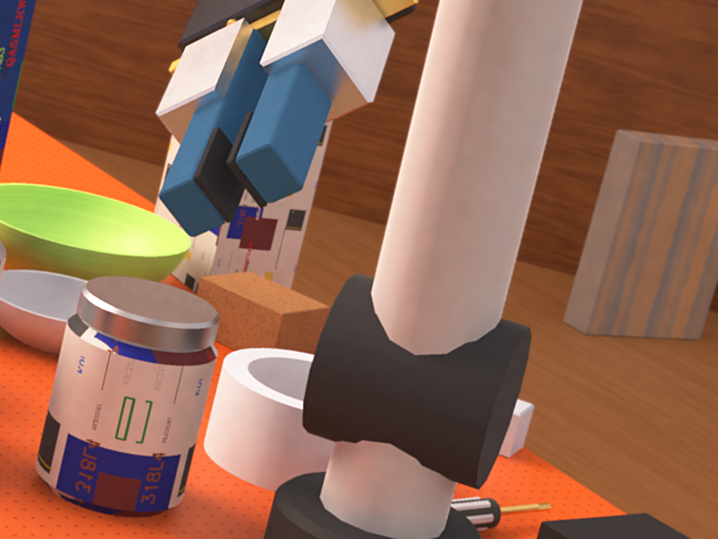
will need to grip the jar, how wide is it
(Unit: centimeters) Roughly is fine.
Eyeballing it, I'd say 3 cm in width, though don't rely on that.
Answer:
7 cm
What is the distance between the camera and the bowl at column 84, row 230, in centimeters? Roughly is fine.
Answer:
152 cm
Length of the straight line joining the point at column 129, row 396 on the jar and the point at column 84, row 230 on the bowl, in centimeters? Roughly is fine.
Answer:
46 cm
